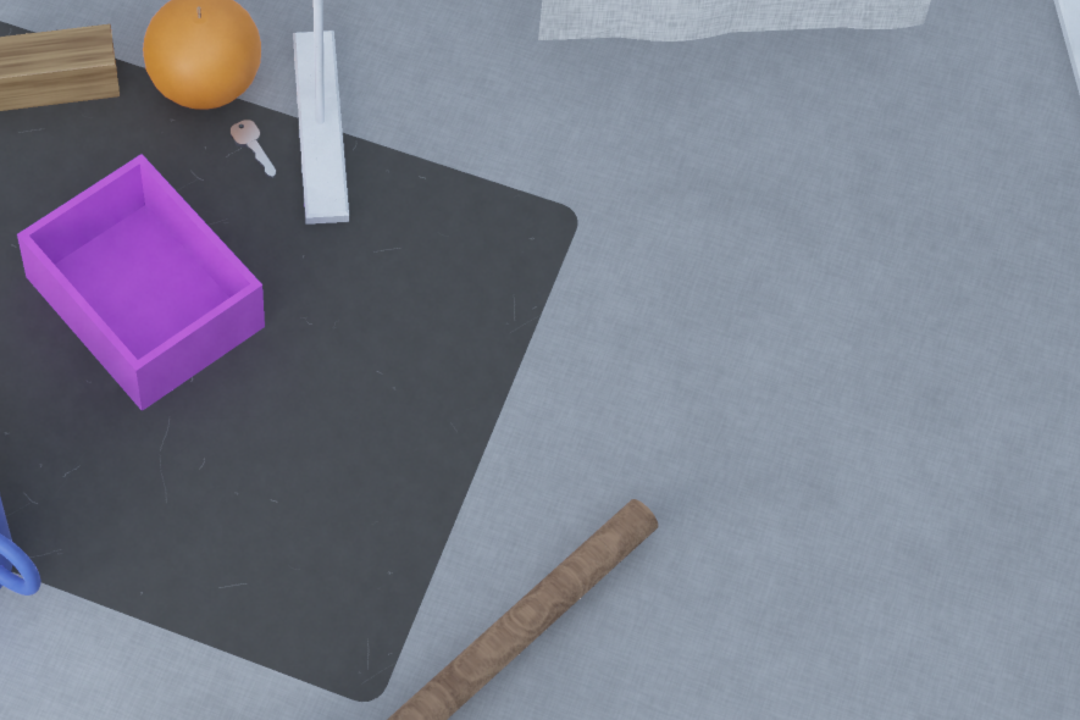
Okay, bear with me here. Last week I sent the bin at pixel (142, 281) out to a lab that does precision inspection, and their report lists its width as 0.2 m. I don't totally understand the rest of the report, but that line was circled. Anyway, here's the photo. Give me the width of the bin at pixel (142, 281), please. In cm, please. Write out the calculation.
True size = 20.0 cm (your figure)
There's nothing to calculate: the width is 20.0 cm.
